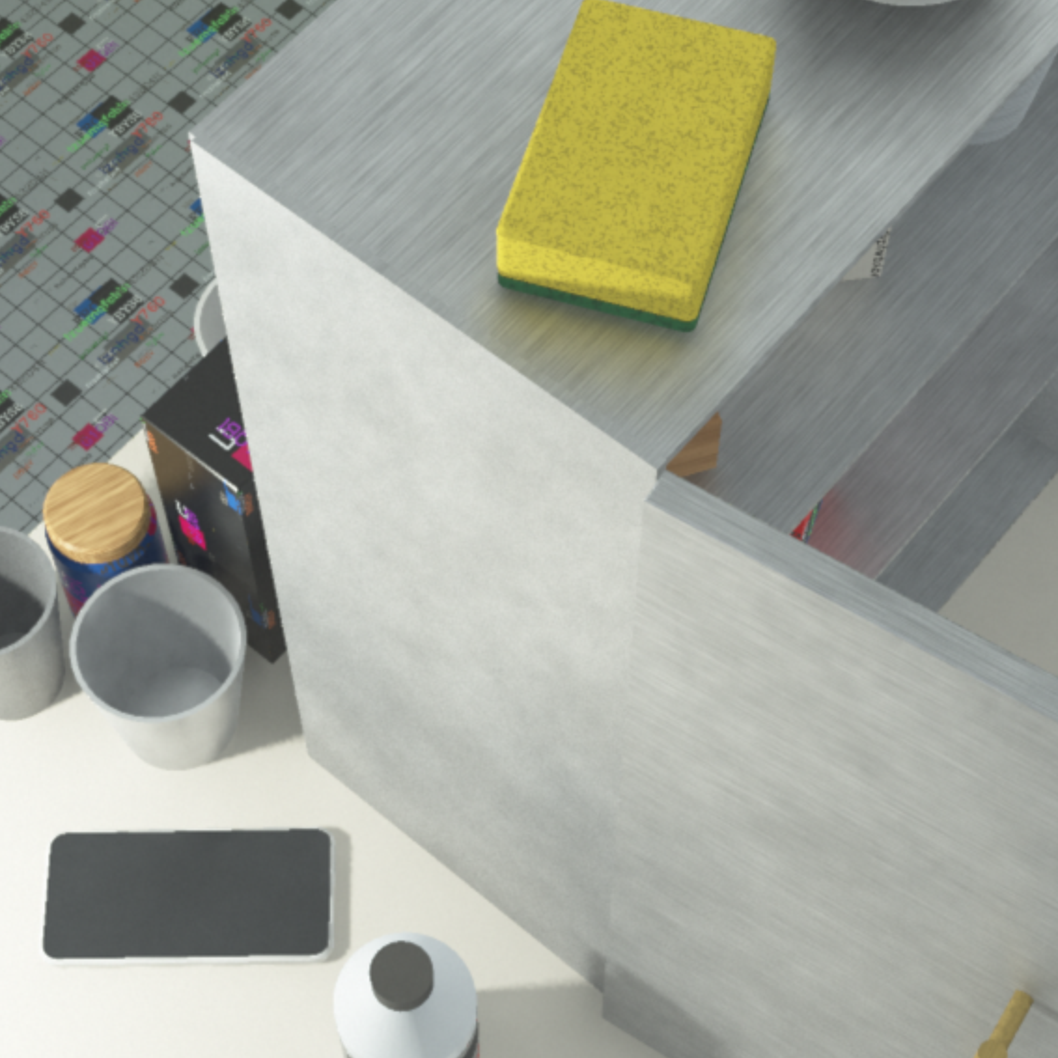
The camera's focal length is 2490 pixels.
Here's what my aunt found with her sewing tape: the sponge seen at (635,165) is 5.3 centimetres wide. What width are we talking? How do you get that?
Physical size: about 5.3 cm (given)
Answer: 5.3 cm
